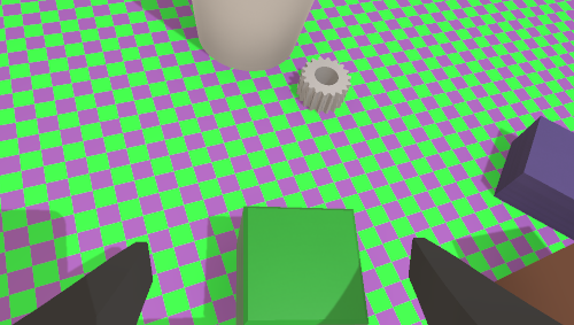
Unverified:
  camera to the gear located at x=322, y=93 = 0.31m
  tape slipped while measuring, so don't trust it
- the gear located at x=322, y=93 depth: 0.224m
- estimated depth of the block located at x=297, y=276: 0.146m
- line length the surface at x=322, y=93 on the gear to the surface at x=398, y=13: 0.106m
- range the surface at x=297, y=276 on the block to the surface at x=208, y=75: 0.132m
